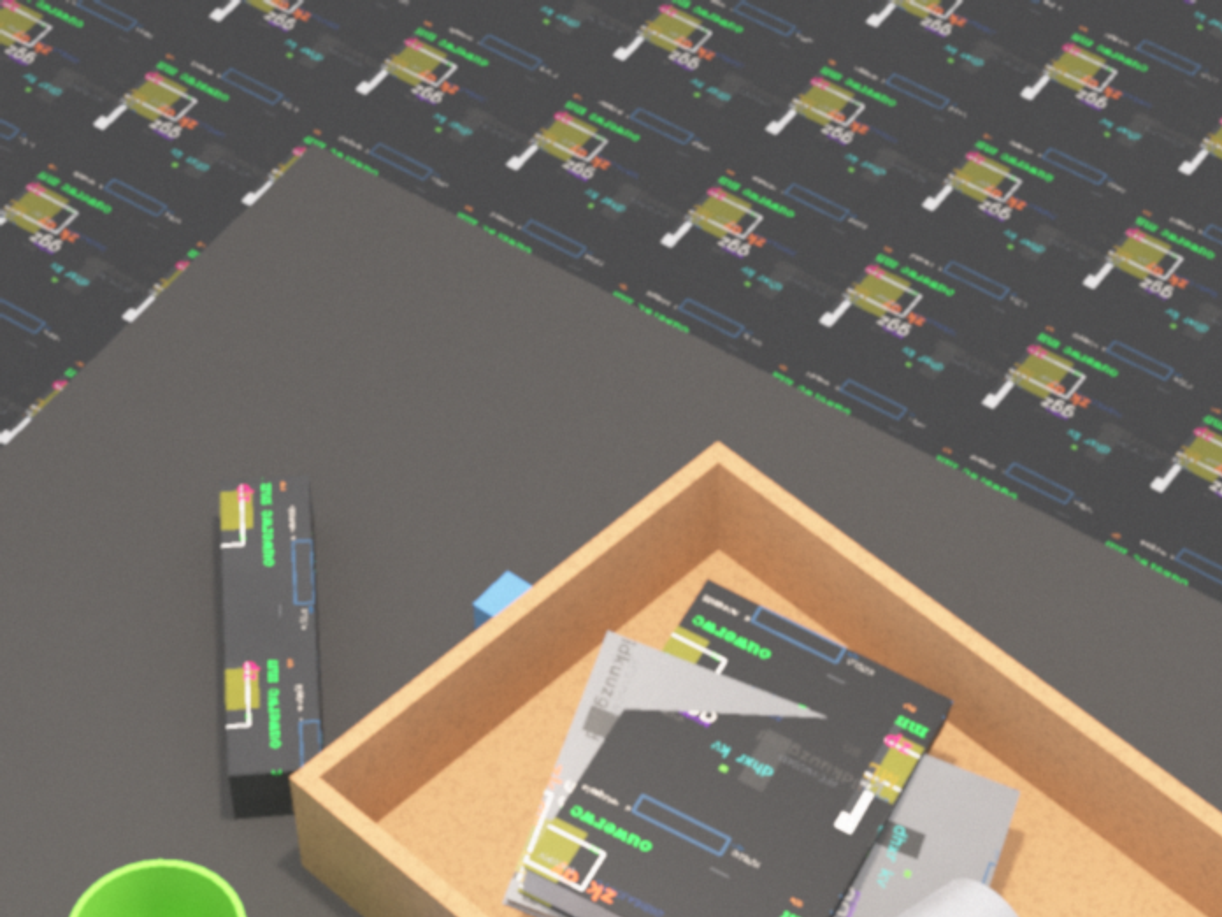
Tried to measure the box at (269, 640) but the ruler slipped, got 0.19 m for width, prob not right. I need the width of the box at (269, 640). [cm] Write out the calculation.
Depth ≈ 218.8 cm
Edges: (224, 648), (319, 644)
Size in the image = √((319 - 224)² + (648 - 644)²) = 95 px
Focal length ≈ 4290 px
Real size = depth · size in the image / focal length = 218.8 · 95 / 4290 = 4.8 cm
